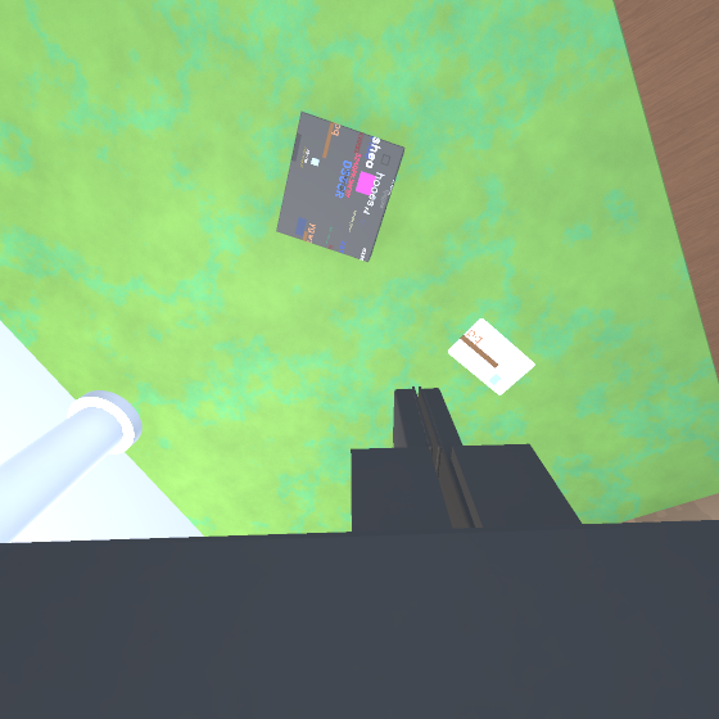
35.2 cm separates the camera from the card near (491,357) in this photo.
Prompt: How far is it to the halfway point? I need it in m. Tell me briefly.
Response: It works out to 0.176 m.

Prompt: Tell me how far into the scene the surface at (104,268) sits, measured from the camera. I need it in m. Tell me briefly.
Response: The surface at (104,268) has a depth from the camera of 0.352 m.

